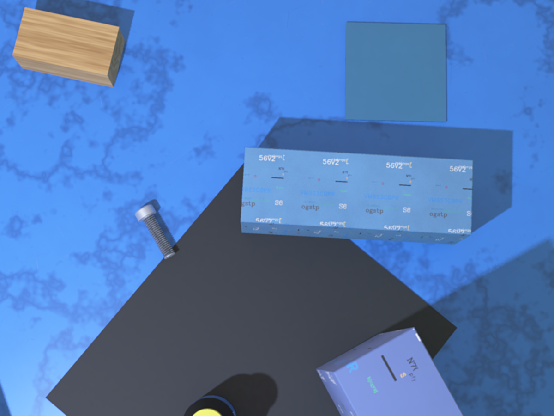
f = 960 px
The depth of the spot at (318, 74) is 94.2 cm.
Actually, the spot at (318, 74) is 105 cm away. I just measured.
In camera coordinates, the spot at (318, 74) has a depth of 105 cm.
